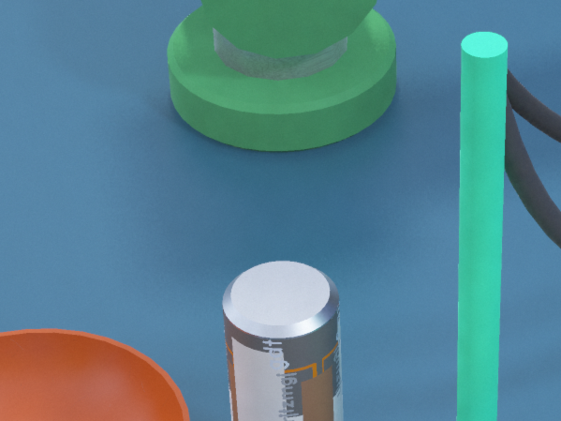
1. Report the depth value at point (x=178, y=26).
132.4 cm
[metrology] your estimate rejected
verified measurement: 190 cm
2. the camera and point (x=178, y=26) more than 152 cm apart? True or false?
true
